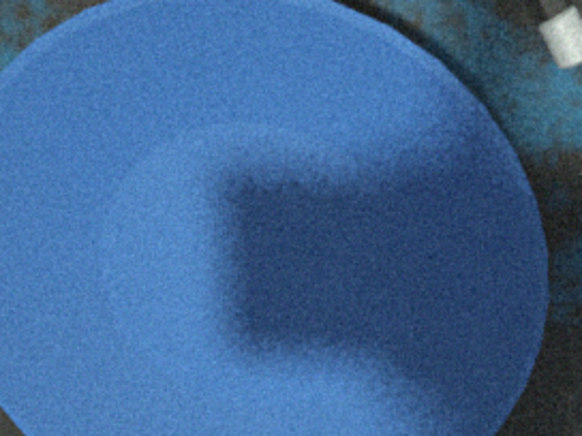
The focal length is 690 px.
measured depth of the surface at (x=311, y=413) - 23.3 centimeters
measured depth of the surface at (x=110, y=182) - 21.4 centimeters
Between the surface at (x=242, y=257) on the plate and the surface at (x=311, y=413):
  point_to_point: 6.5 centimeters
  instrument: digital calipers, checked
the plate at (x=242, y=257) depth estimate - 23.4 centimeters
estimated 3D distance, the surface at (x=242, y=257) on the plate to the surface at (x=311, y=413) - 6.5 centimeters
